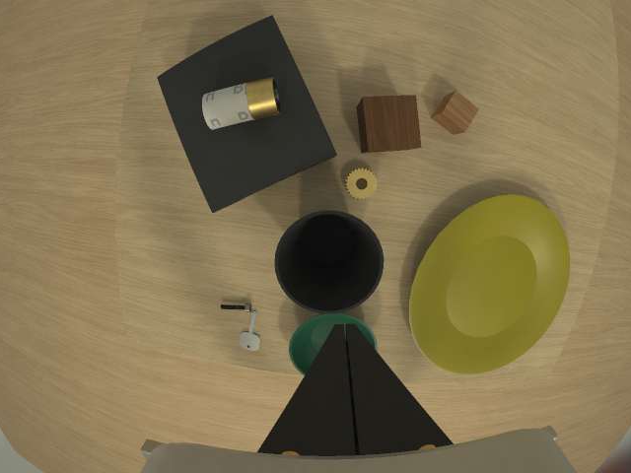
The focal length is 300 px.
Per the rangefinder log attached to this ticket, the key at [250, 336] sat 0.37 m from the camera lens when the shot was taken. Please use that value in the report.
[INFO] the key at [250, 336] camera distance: 0.37 m.
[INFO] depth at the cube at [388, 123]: 0.26 m.
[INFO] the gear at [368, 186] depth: 0.31 m.
